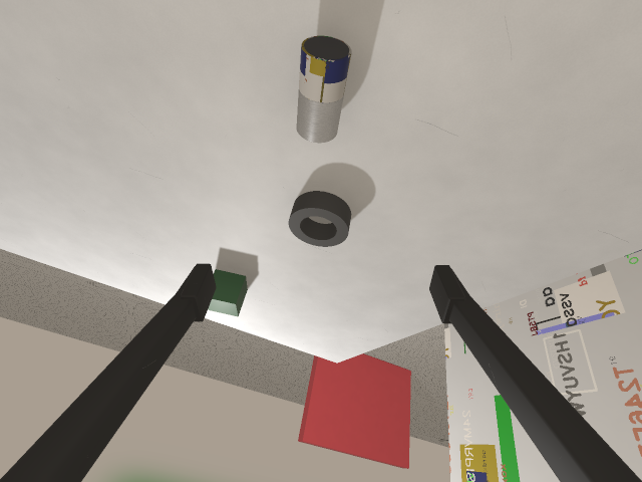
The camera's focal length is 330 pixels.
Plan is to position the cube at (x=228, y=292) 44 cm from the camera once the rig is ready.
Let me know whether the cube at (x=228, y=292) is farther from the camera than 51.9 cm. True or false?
False
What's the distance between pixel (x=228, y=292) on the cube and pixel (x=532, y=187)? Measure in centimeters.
32.6 cm
